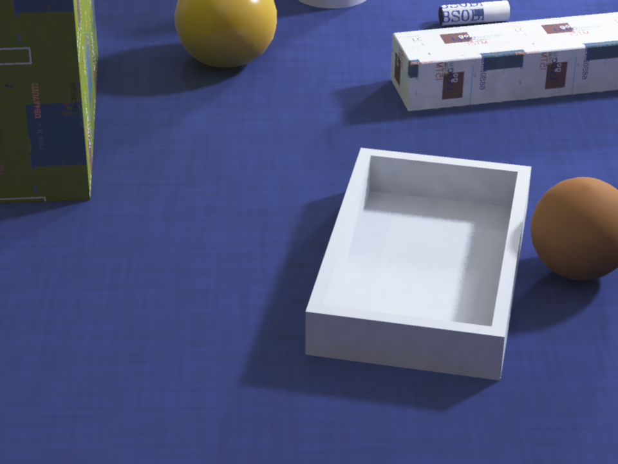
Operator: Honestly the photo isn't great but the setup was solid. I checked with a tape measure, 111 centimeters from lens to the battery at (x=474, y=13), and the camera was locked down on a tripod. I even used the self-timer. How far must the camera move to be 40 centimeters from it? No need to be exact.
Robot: 71 centimeters
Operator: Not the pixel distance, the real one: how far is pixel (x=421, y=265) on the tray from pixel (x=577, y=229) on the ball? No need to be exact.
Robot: about 9 centimeters
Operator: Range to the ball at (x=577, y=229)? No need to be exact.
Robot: about 82 centimeters
